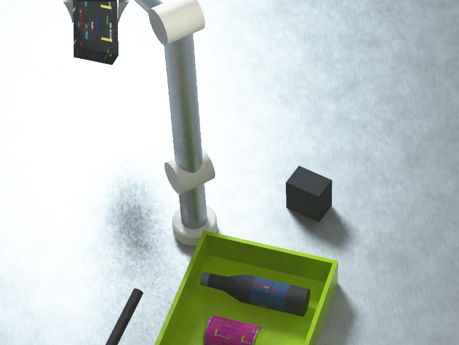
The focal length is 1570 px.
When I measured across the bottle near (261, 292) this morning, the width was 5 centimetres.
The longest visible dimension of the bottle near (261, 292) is 20 centimetres.
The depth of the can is 270 centimetres.
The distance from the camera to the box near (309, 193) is 290 centimetres.
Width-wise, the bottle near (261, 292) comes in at 5 centimetres.
